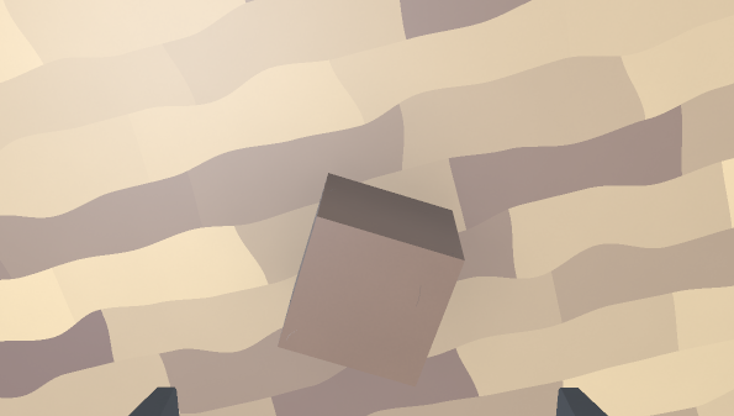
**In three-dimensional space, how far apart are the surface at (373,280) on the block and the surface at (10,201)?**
131 mm

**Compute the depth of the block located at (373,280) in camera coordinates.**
210 mm

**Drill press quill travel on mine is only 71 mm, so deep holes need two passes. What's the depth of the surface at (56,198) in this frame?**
250 mm

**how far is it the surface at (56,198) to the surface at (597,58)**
180 mm

